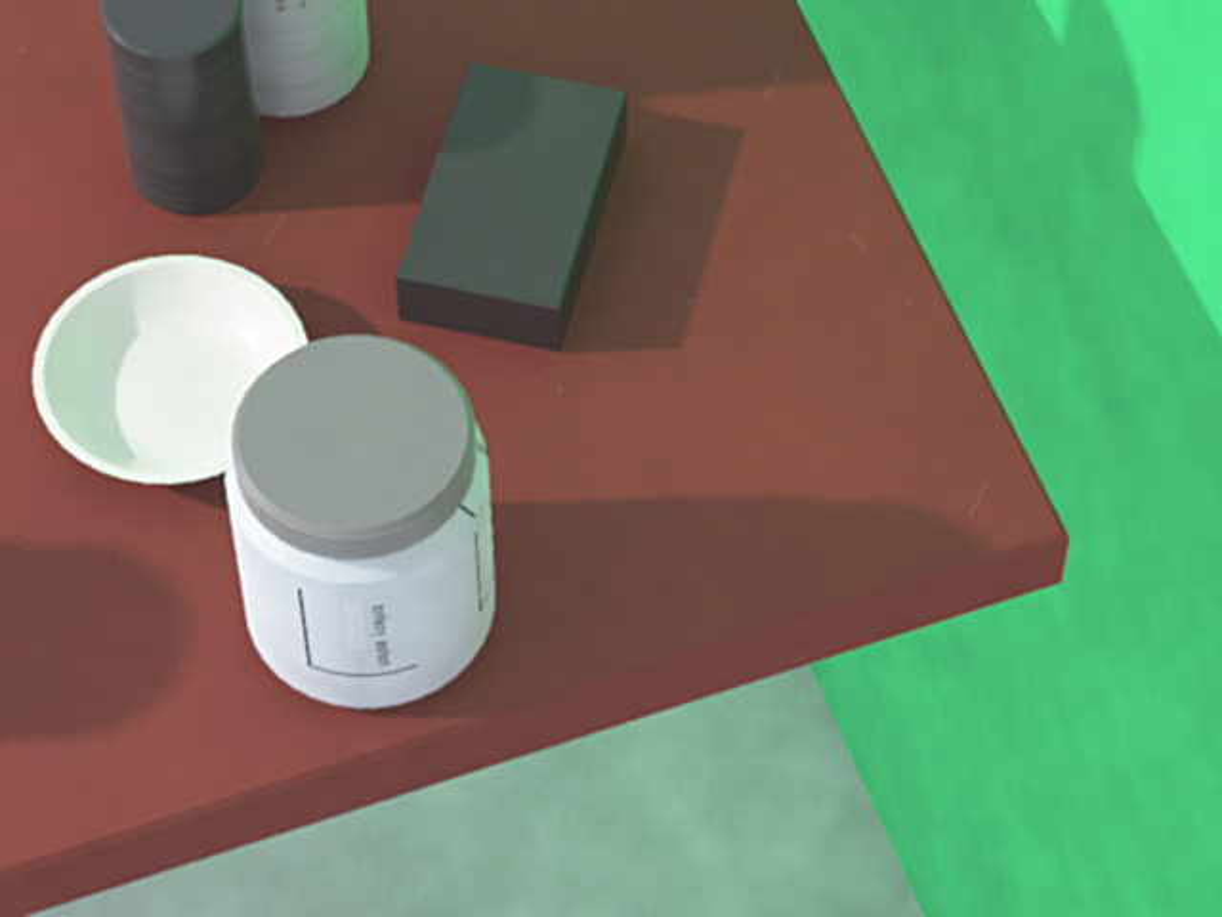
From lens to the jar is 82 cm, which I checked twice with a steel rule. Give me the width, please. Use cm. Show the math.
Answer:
Distance ≈ 82.0 cm (from the question)
Opposite edges: (235, 541), (489, 501)
Span in pixels = √((489 − 235)² + (541 − 501)²) = 257 px
Focal length ≈ 3810 px
True span = distance × span in pixels ÷ focal length = 82.0 × 257 ÷ 3810 = 5.5 cm
